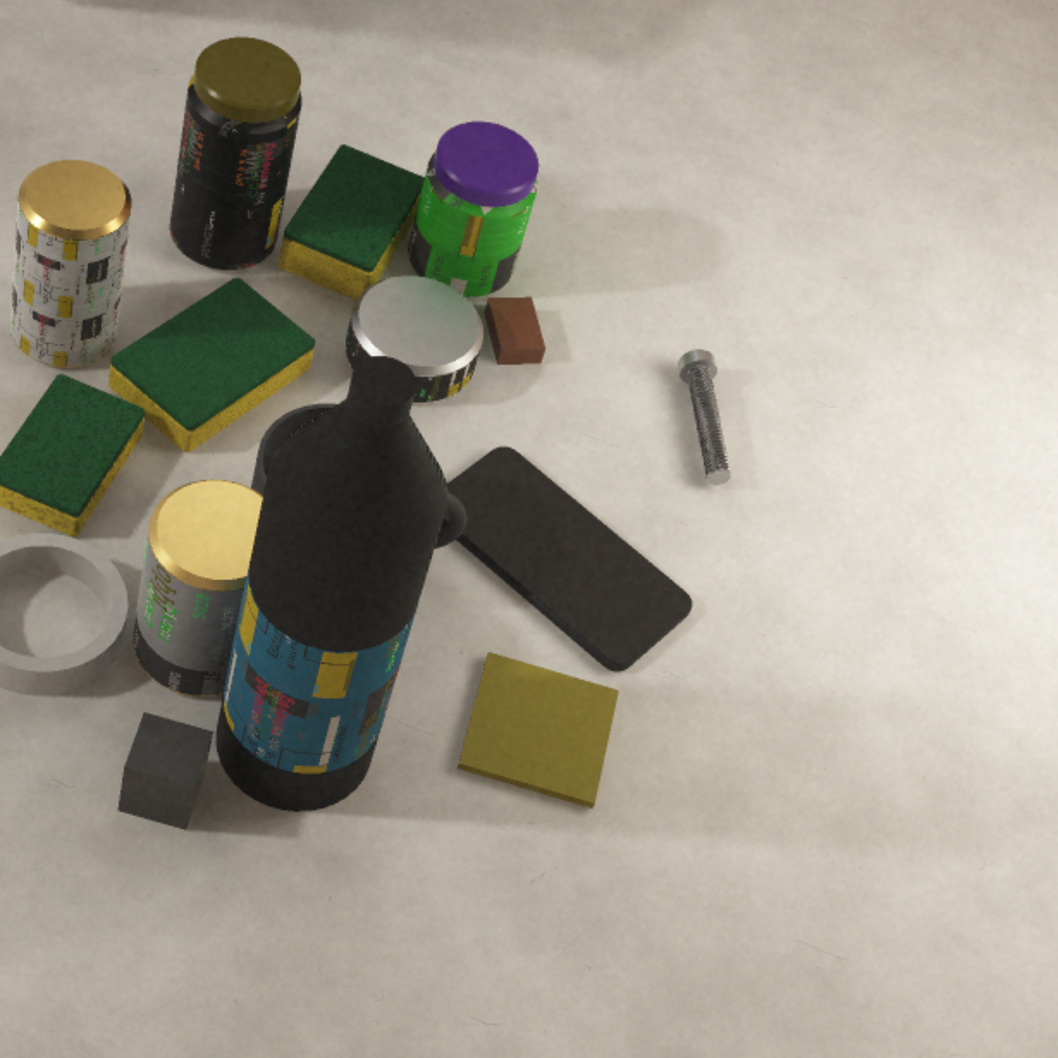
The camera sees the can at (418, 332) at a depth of 147 cm.
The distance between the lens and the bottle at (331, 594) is 112 cm.
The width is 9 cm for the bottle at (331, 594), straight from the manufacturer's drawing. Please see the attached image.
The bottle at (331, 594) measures 9 cm across.
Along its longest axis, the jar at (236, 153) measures 16 cm.
